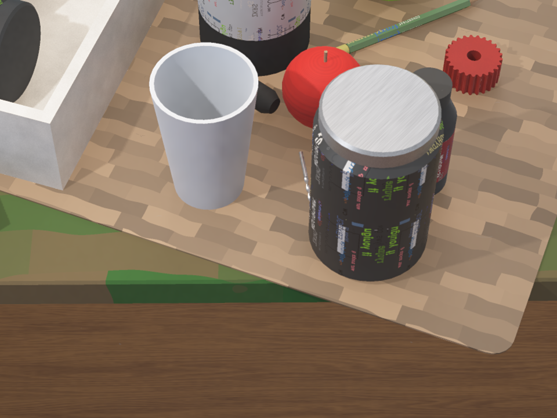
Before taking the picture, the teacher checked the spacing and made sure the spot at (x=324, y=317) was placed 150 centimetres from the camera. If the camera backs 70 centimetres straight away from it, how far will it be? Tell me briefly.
That comes to 220 centimetres.
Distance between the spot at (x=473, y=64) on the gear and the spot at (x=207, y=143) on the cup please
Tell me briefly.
Straight line: 21 centimetres.
